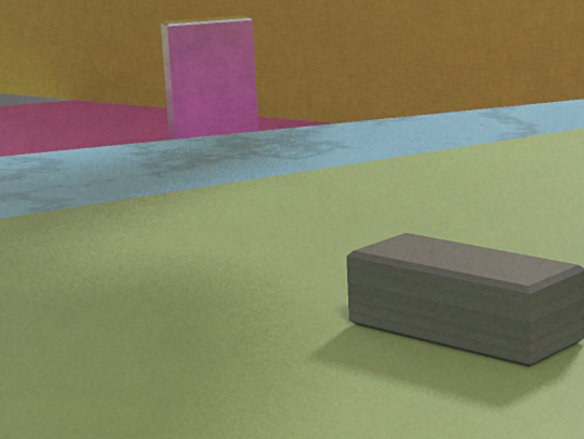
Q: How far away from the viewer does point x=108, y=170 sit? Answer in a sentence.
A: That's 46.5 centimetres.
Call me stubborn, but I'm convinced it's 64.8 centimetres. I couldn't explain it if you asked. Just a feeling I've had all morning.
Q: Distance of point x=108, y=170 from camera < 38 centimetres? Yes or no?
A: no
